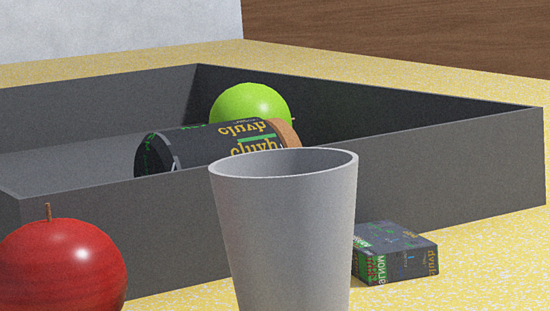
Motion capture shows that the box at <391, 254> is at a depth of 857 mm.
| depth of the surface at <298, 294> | 725 mm |
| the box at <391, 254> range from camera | 857 mm |
